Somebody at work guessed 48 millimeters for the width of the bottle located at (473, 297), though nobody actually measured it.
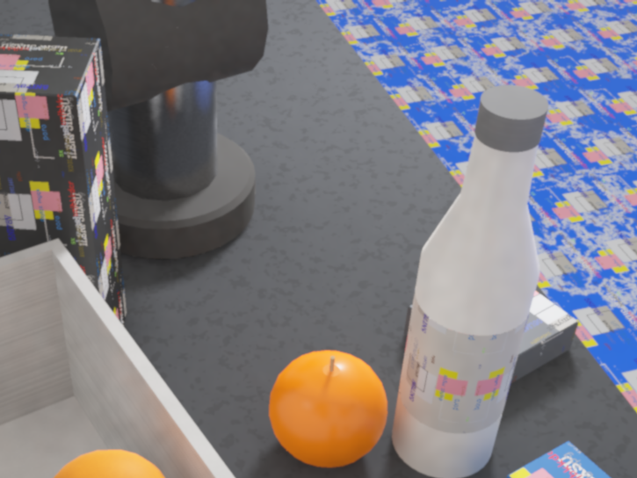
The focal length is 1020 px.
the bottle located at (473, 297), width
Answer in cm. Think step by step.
Distance from the camera ≈ 51.2 cm
Opposite edges: (419, 266), (532, 296)
Apparent span = √((532 − 419)² + (296 − 266)²) = 117 px
True span = distance from the camera × apparent span ÷ focal length = 51.2 × 117 ÷ 1020 = 5.9 cm
